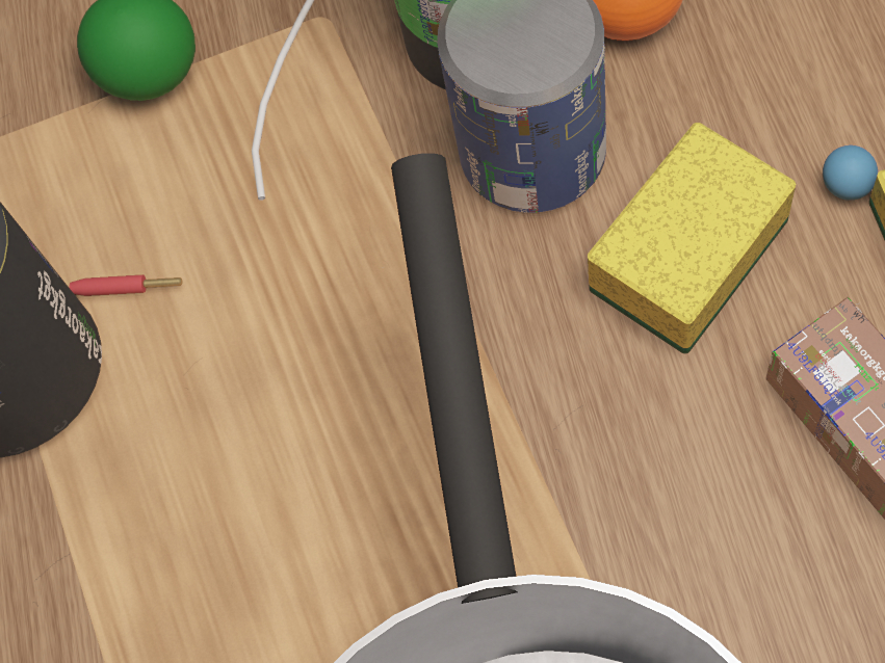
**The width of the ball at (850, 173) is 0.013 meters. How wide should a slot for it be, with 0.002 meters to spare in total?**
0.015 meters

